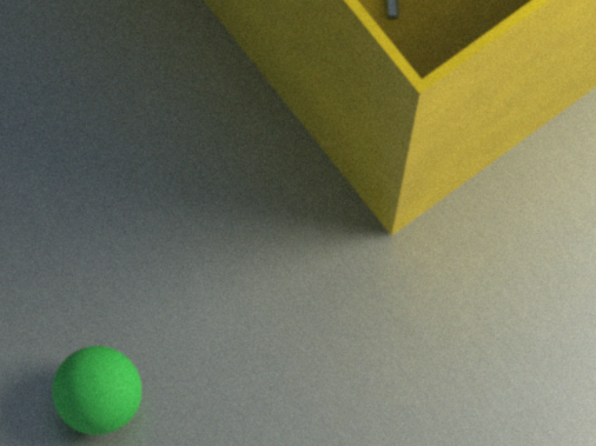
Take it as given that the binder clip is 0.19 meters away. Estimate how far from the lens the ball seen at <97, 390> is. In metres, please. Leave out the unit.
2.16
